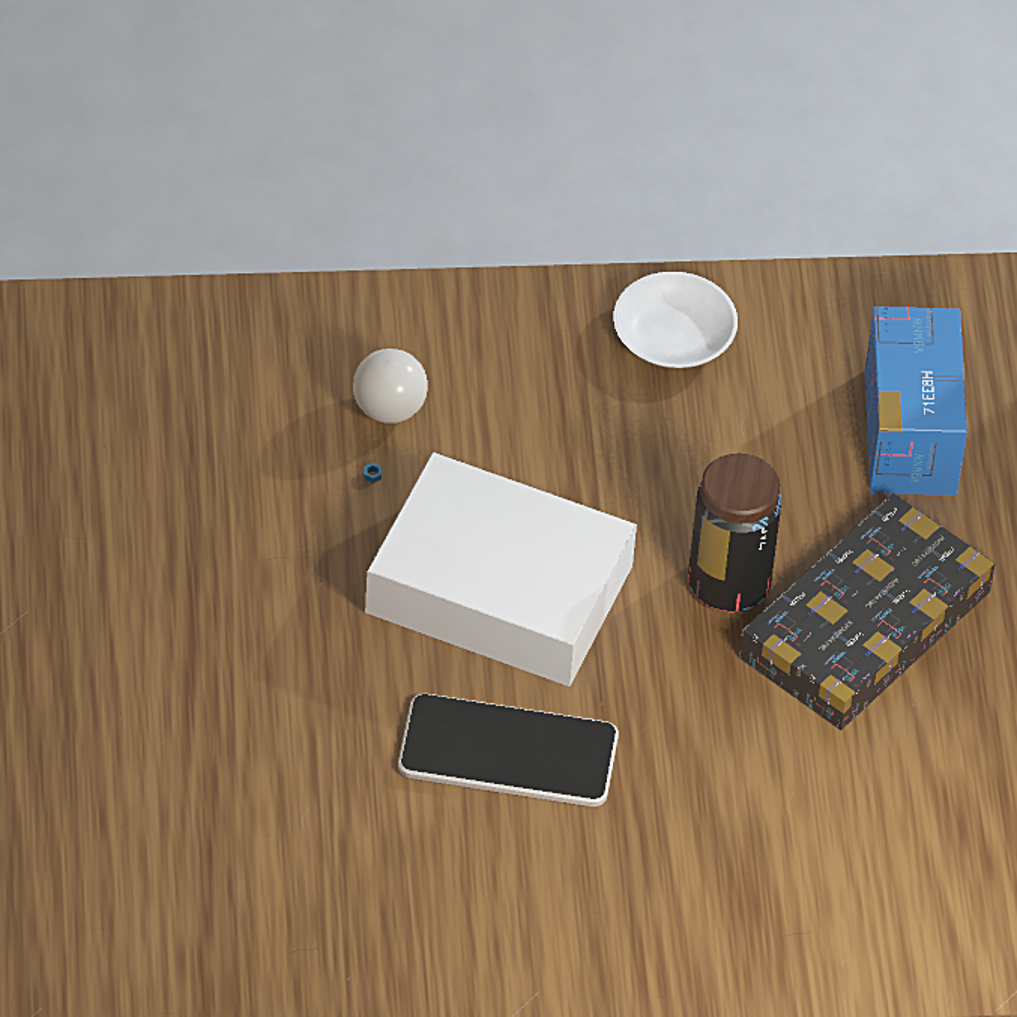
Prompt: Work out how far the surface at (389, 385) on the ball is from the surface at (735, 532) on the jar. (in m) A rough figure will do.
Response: About 0.3 meters

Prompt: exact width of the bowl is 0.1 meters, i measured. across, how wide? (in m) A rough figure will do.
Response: 0.1 meters

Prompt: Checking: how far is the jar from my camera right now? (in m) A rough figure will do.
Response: About 5.2 meters

